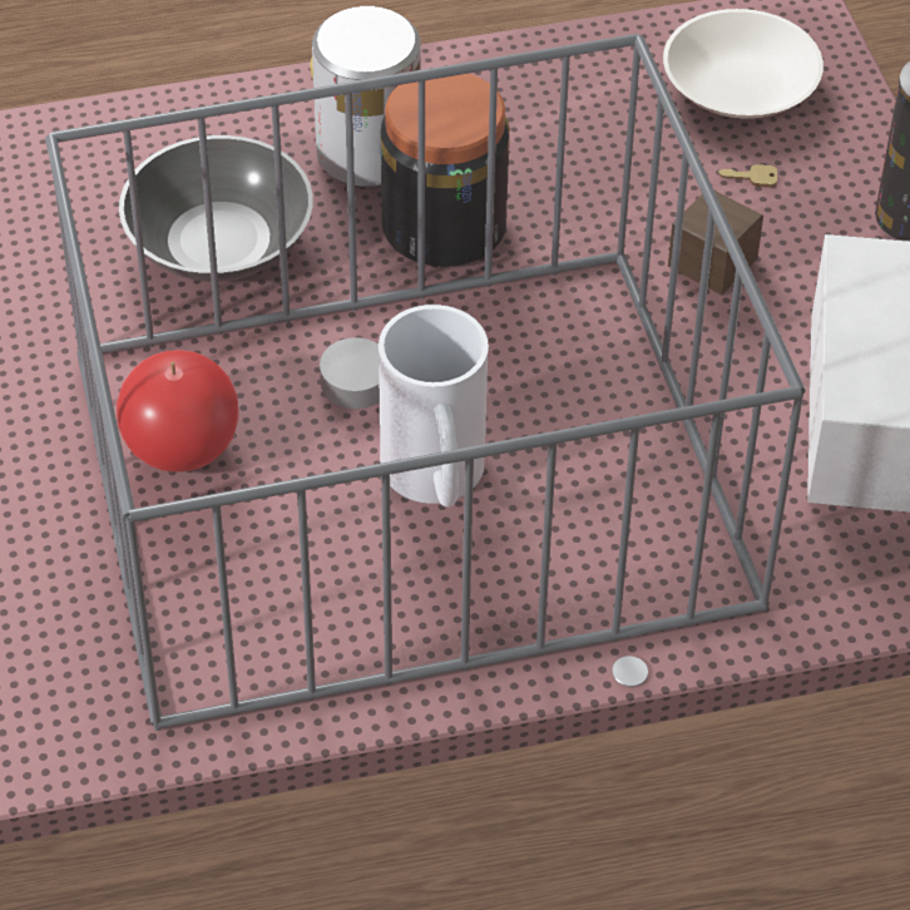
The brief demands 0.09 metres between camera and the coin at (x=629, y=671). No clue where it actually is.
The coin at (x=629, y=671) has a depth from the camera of 1.51 metres.
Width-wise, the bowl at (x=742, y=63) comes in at 0.11 metres.
